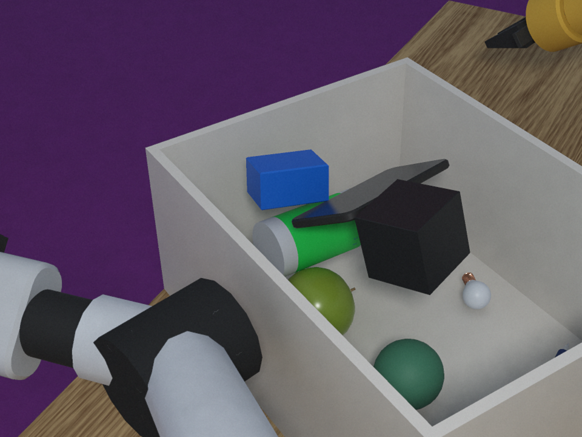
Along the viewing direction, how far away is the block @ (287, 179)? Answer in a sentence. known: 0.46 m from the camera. The depth of the block @ (287, 179) is 0.46 m.
